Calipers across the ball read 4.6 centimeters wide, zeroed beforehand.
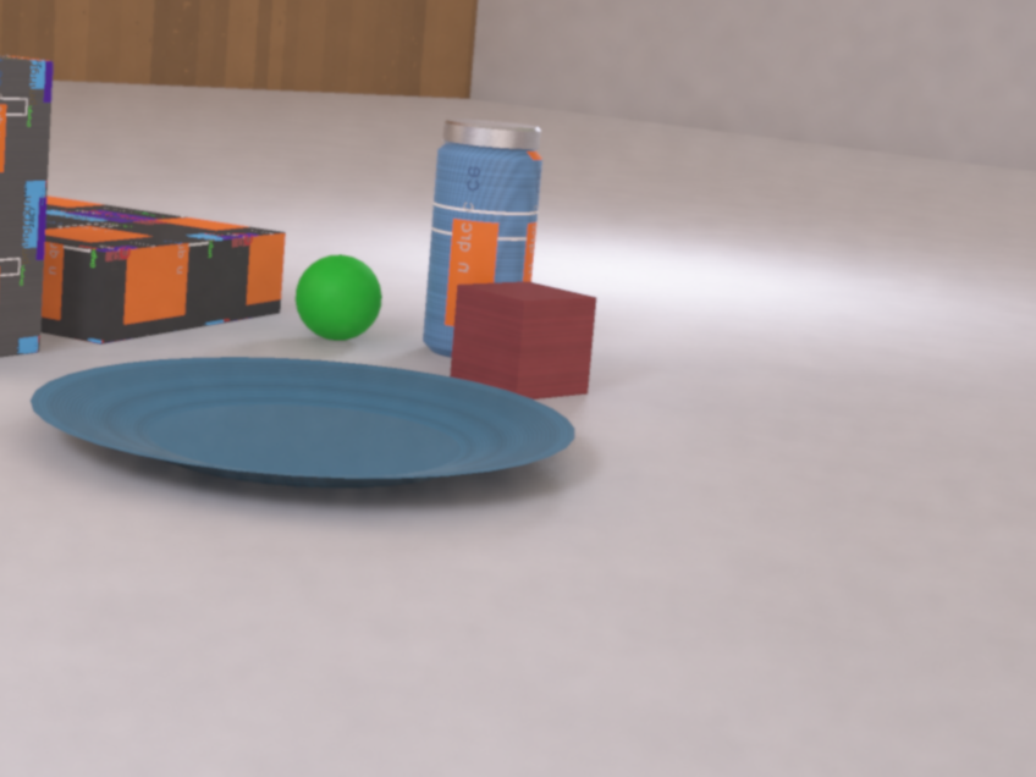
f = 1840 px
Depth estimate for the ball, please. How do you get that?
Real size = 4.6 cm (as stated)
Edges: (296, 297), (381, 297)
Size in the image = 381 - 296 = 85 px
Distance from the camera = focal length * real size / size in the image = 1840 * 4.6 / 85 = 99.6 cm
